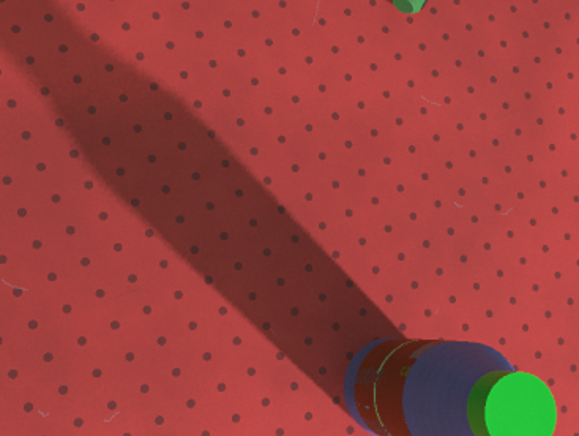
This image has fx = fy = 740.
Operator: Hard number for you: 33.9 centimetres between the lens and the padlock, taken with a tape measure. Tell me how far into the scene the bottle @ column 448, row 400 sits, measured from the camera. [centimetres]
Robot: 29 cm
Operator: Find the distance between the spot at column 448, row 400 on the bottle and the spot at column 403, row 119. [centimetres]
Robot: 17.3 cm
